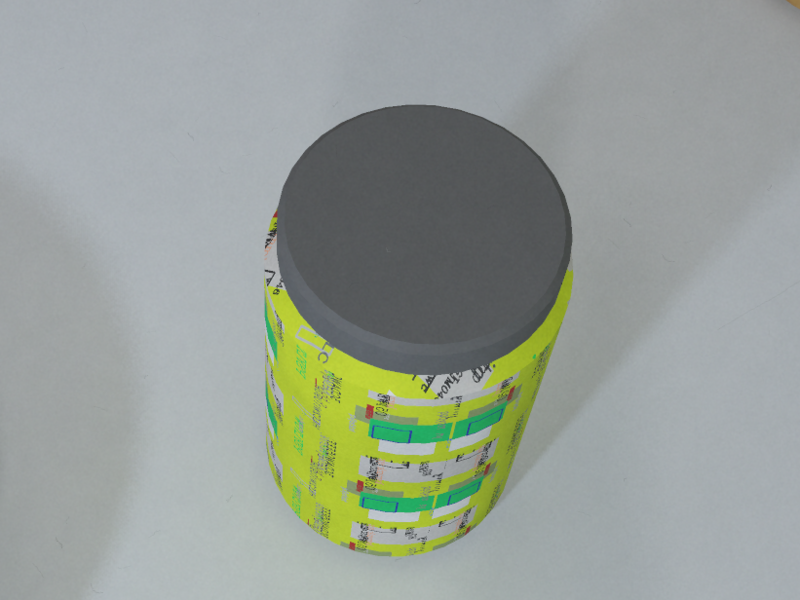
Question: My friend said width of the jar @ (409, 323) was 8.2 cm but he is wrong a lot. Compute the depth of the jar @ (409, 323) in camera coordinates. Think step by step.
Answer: True size ≈ 7.8 cm
Opposite edges: (265, 330), (558, 330)
Size in pixels = 558 - 265 = 293 px
Focal length ≈ 1500 px
Depth = focal length · true size / size in pixels = 1500 · 7.8 / 293 = 39.9 cm
